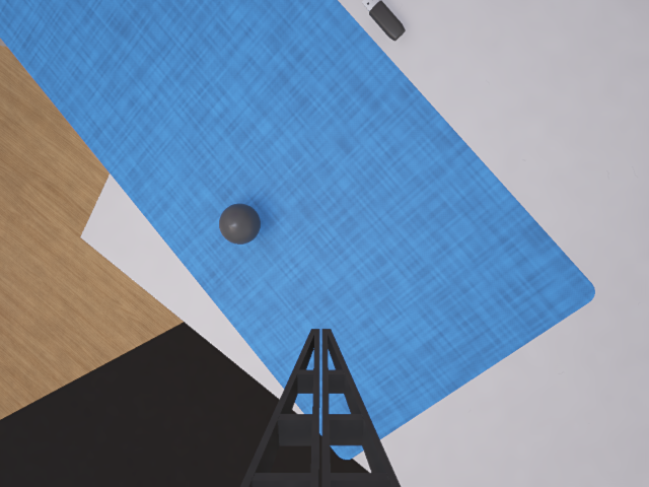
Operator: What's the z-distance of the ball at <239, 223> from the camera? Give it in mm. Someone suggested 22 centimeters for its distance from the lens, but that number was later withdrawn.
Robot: 437 millimeters.
